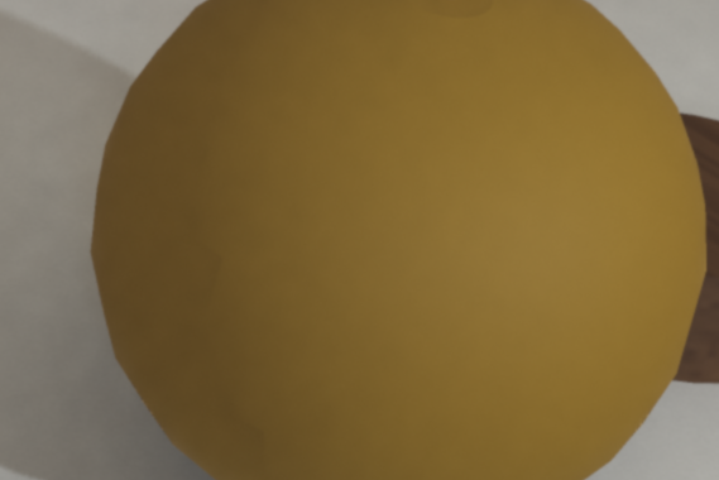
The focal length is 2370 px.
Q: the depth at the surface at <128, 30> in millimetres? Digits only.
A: 428
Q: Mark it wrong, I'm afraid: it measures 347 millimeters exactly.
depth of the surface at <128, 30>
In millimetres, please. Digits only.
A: 347
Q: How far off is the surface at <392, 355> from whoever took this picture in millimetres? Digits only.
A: 229
